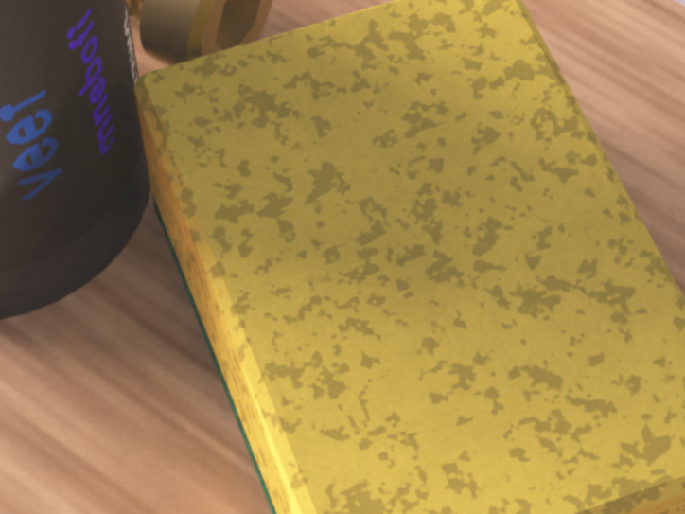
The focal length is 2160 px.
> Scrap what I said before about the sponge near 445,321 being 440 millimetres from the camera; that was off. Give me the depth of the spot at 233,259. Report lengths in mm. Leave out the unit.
372
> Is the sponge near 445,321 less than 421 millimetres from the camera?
Yes
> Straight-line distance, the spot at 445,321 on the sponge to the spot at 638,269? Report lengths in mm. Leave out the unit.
35
